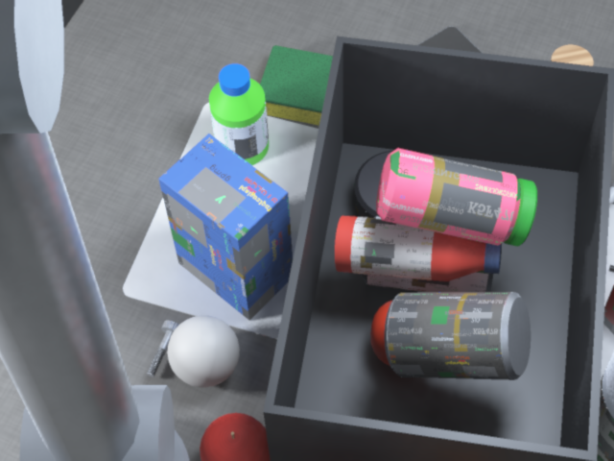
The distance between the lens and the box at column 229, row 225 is 107 centimeters.
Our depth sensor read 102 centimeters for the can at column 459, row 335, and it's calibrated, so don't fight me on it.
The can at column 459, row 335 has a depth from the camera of 102 centimeters.
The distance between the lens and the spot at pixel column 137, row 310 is 121 centimeters.
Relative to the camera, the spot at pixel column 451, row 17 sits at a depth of 138 centimeters.
